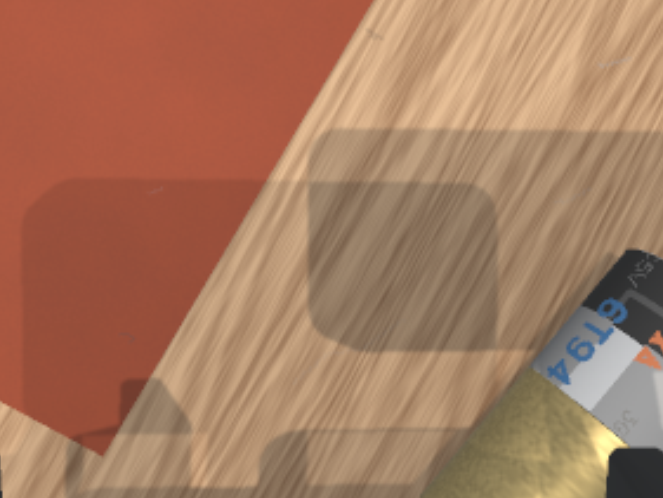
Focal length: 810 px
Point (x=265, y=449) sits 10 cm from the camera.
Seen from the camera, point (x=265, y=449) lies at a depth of 10 cm.
